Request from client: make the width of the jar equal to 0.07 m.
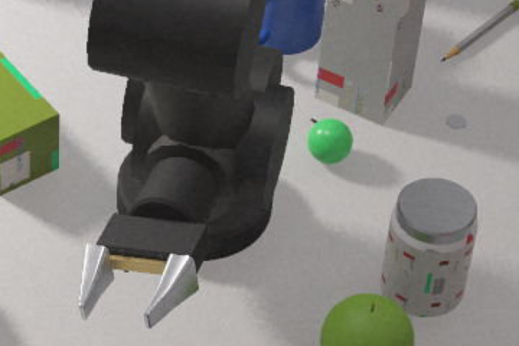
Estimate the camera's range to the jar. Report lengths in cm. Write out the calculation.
Physical size ≈ 7.5 cm
Edge pixels: (386, 240), (471, 254)
Size in pixels = √((471 − 386)² + (254 − 240)²) = 86 px
Focal length ≈ 2380 px
Distance from the camera = focal length × physical size ÷ size in pixels = 2380 × 7.5 ÷ 86 = 207.6 cm
